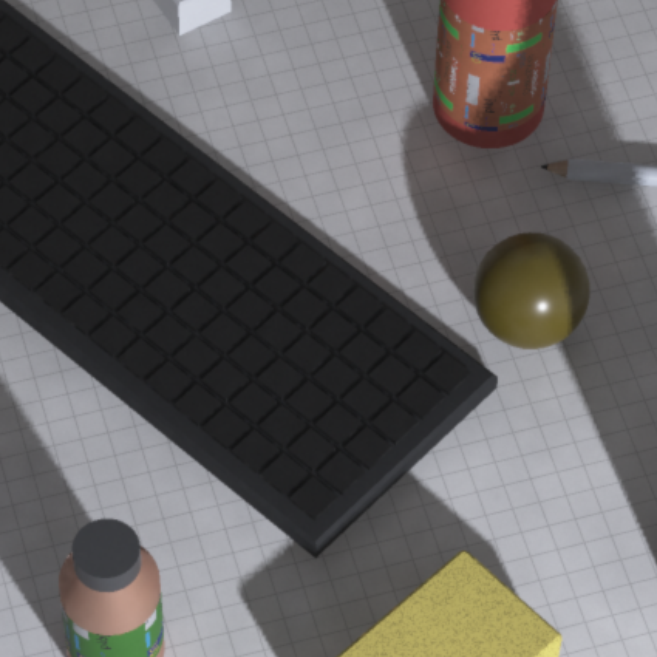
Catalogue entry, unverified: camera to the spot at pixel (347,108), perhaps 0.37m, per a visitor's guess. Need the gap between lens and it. The spot at pixel (347,108) is at a depth of 1.6m.
